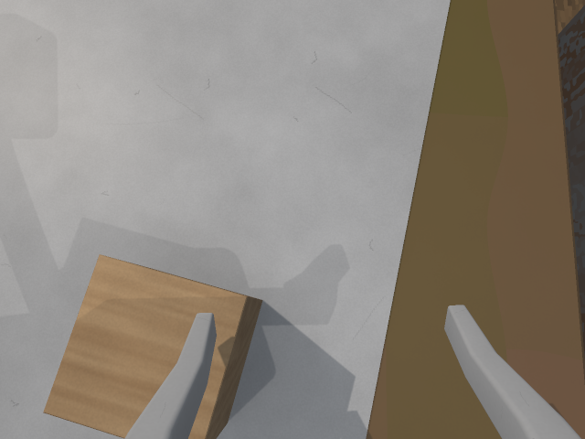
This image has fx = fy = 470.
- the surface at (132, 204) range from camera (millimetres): 210
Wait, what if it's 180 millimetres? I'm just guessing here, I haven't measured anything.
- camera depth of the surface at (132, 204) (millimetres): 210
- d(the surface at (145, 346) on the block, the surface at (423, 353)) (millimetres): 113
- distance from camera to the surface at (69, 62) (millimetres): 225
